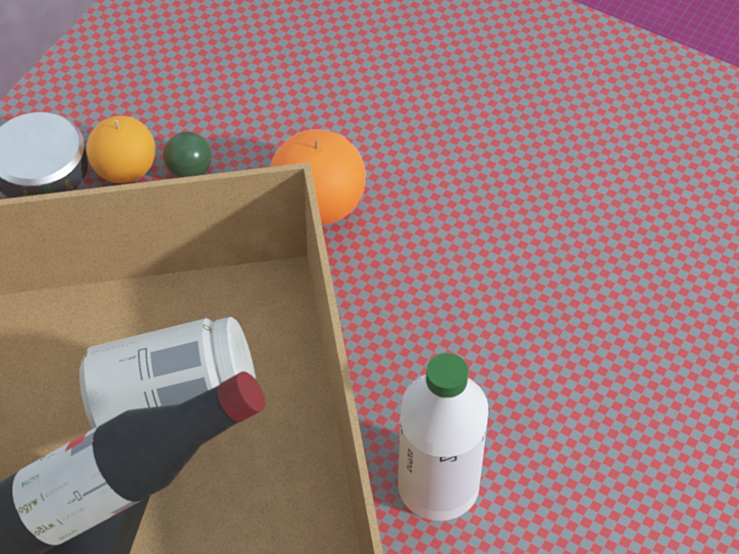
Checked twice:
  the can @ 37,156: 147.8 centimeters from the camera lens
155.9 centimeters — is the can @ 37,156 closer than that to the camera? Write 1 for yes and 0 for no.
1

